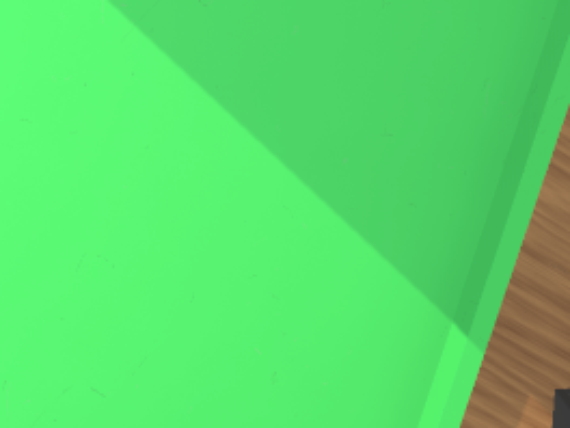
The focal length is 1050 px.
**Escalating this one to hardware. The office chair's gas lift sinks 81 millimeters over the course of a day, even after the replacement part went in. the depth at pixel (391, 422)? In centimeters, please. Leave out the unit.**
26.2

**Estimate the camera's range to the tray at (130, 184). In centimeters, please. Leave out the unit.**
22.6

